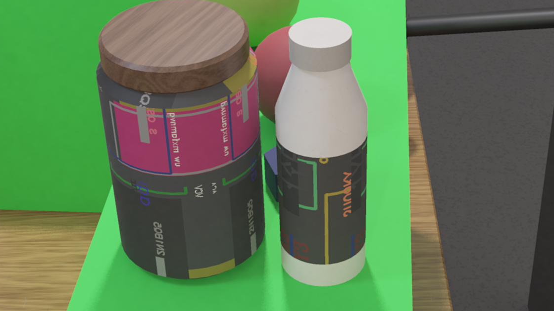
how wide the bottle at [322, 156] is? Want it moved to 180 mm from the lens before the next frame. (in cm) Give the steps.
Distance from the camera: about 53.2 cm
Opposite edges: (277, 151), (367, 151)
Size in the image = 367 - 277 = 90 px
Focal length: about 1070 px
True size = distance from the camera * size in the image / focal length = 53.2 * 90 / 1070 = 4.5 cm
